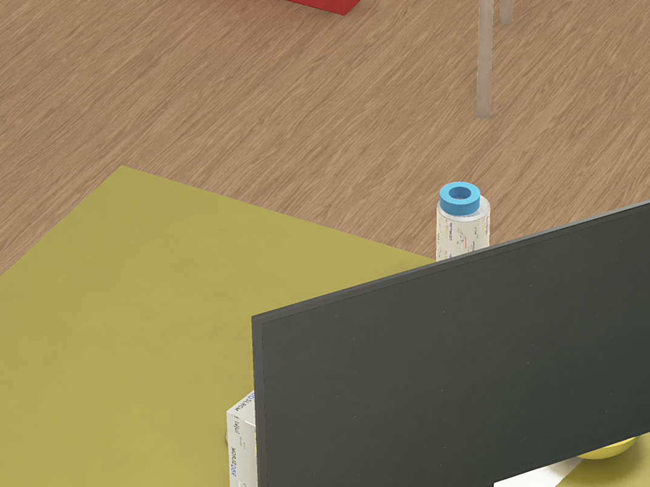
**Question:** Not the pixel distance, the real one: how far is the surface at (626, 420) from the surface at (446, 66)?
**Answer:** The 3D distance between the surface at (626, 420) and the surface at (446, 66) comes to 228 cm.

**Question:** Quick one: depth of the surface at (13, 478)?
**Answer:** The distance between the lens and the surface at (13, 478) is 335 cm.

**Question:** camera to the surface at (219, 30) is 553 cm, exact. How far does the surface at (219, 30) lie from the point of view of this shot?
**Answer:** The camera is separated from the surface at (219, 30) by 553 cm.

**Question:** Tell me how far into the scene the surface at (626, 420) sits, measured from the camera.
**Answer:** The distance from the camera to the surface at (626, 420) is 320 cm.

